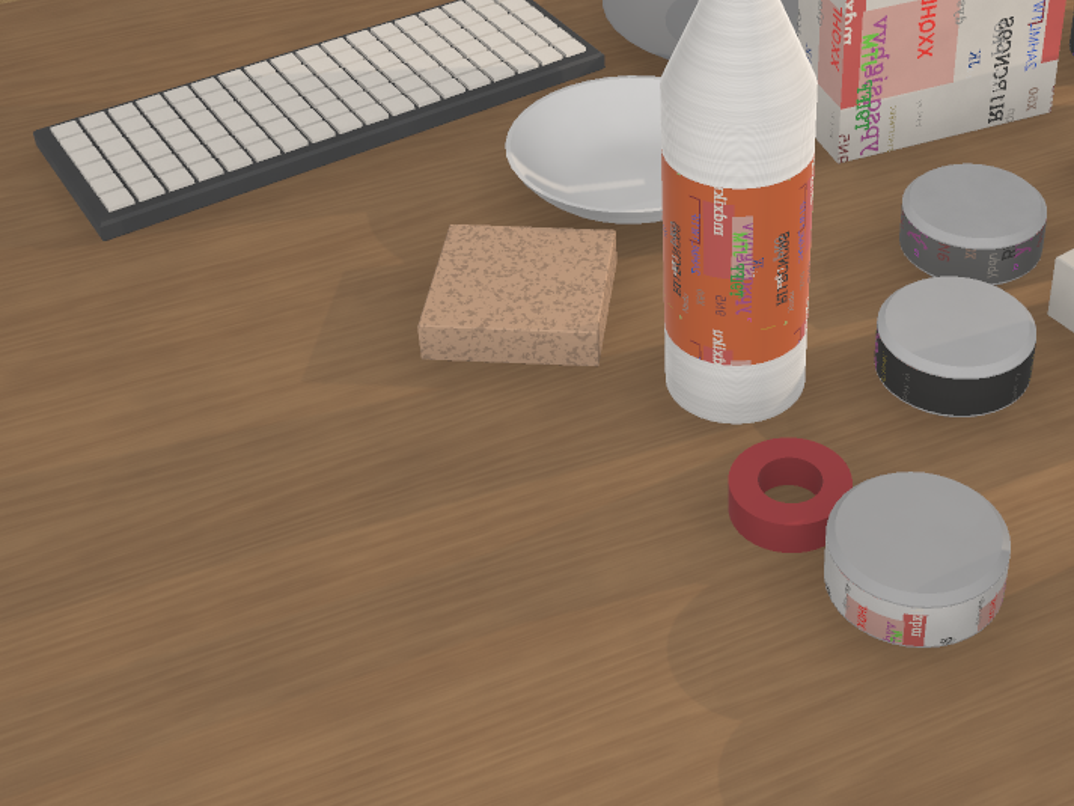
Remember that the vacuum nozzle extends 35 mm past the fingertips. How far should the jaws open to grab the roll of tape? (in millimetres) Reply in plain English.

The roll of tape has a width of 55 mm.

